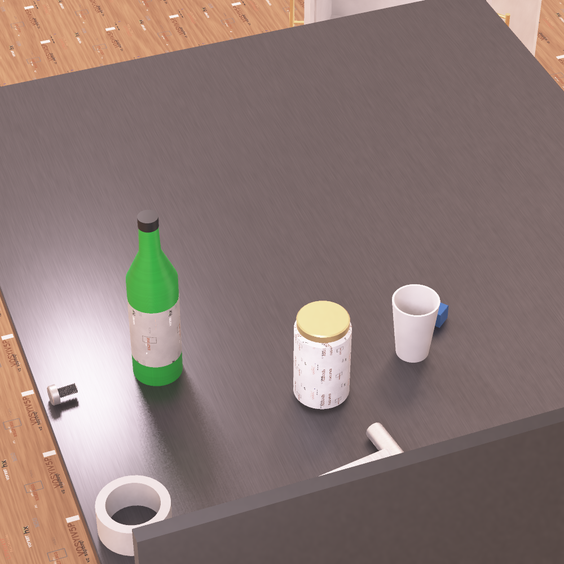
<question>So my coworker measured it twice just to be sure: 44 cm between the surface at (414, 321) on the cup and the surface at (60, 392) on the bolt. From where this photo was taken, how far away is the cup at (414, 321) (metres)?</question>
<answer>about 2.01 m</answer>
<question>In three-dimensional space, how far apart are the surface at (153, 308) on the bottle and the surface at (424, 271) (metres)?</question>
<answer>about 0.42 m</answer>
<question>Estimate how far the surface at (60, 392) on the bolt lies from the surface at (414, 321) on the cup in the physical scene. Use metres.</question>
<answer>0.44 m</answer>
